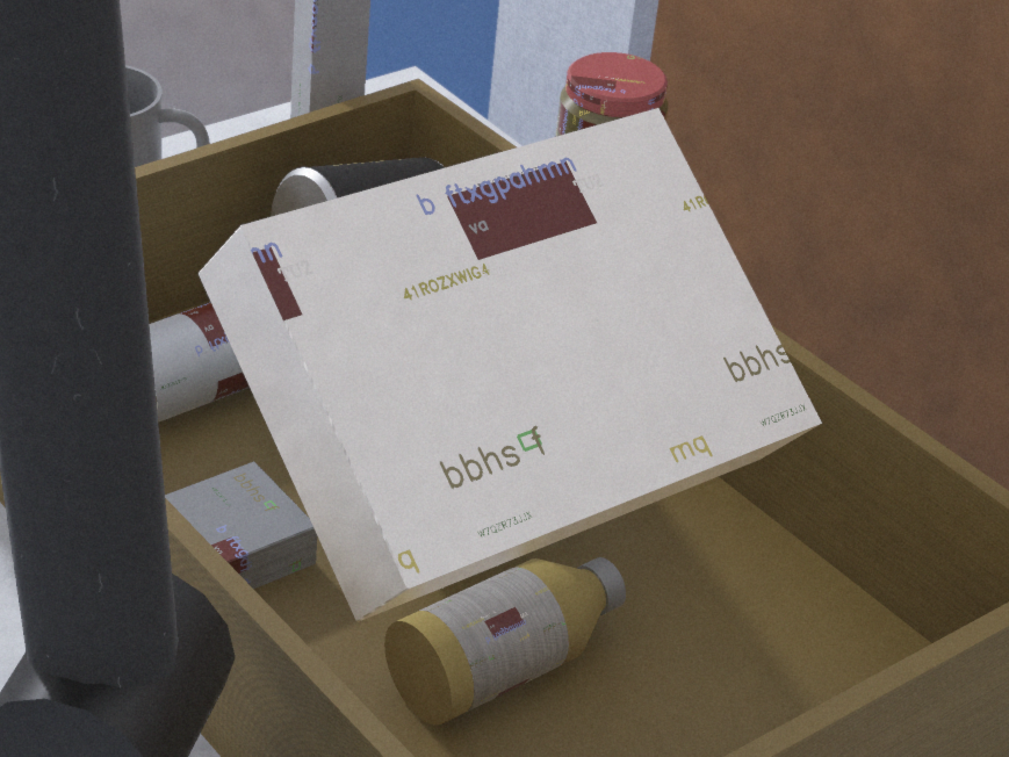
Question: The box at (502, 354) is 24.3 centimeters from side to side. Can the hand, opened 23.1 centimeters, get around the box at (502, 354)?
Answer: nope

